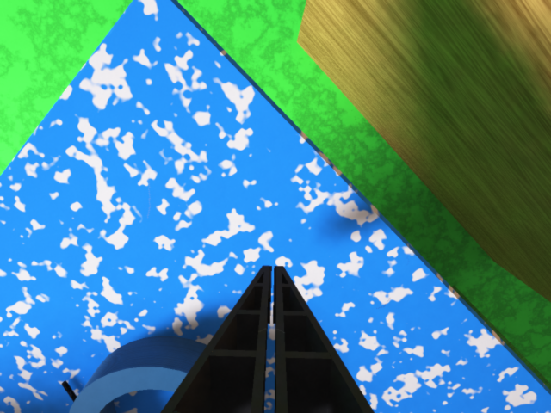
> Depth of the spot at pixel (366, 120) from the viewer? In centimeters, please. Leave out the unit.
89.6
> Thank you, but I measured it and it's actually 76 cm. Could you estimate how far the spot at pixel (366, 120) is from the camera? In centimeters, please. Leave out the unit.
76
